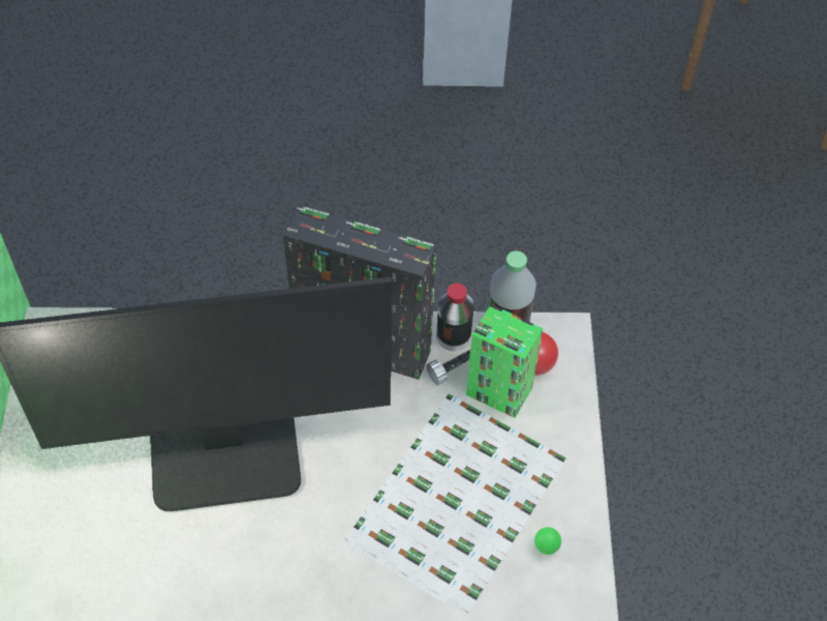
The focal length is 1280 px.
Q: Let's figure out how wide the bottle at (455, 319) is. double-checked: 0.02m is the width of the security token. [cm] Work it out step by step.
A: Depth ≈ 198.5 cm
Endpoints: (437, 315), (472, 318)
Apparent size = sqrt((472 - 437)^2 + (318 - 315)^2) = 35 px
True size = depth * apparent size / focal length = 198.5 * 35 / 1280 = 5.4 cm
